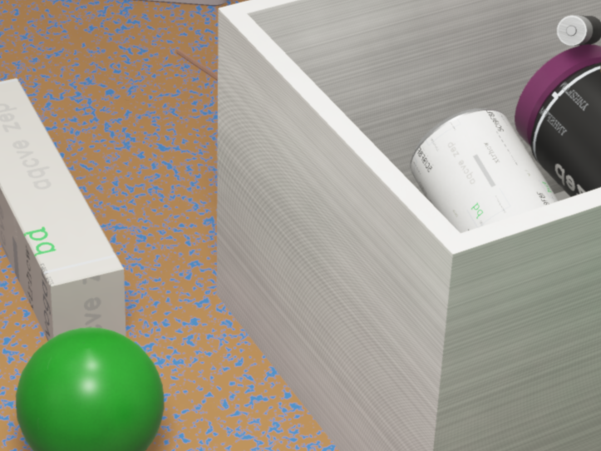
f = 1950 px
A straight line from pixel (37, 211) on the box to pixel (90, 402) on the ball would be 15.4cm long.
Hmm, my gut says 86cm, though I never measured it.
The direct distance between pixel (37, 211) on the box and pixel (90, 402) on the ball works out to 15.4cm.
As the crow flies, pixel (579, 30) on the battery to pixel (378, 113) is 10.9cm.
